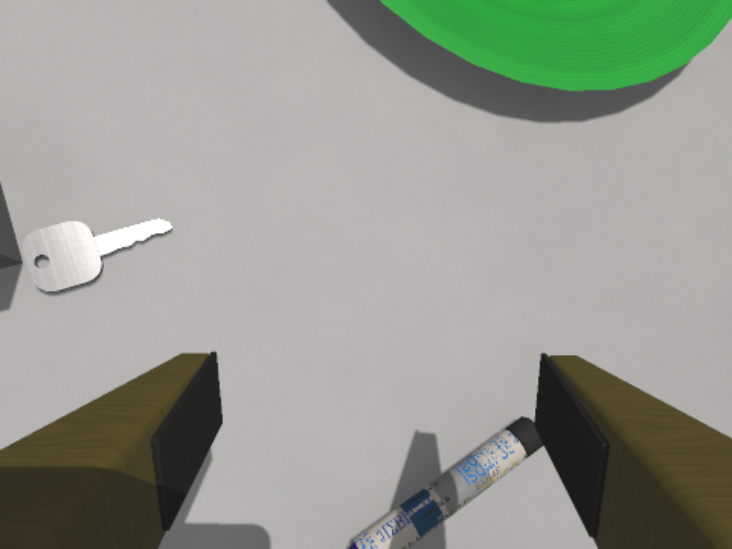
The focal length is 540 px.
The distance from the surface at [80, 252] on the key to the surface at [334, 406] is 89 mm.
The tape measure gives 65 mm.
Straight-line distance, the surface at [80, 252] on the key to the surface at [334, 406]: 65 mm.
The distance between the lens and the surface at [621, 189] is 157 mm.
